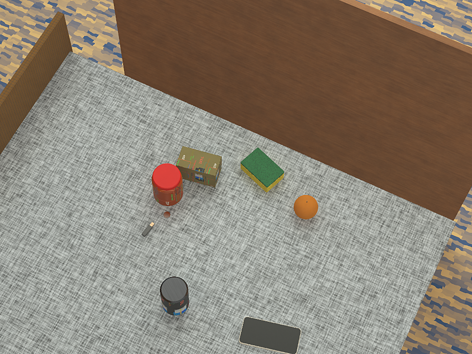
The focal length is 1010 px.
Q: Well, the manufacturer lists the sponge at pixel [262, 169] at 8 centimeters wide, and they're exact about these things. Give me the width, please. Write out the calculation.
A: True size ≈ 8.0 cm (your figure)
Answer: 8.0 cm
